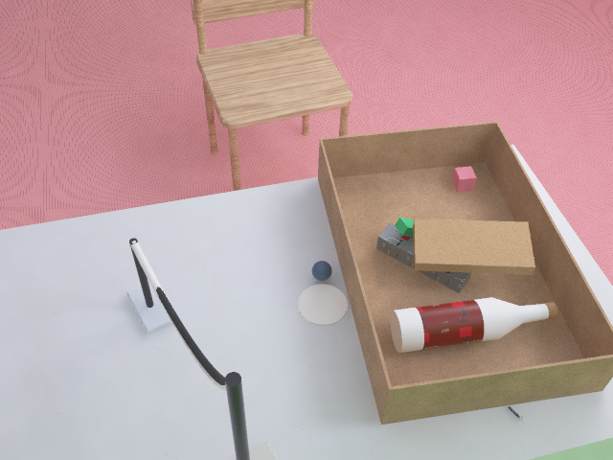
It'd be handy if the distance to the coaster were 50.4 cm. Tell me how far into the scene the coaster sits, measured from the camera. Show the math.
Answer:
Real size ≈ 9.4 cm
Endpoints: (298, 304), (347, 304)
Size in the image = 347 − 298 = 49 px
Focal length ≈ 670 px
Depth = focal length × real size / size in the image = 670 × 9.4 / 49 = 128.5 cm
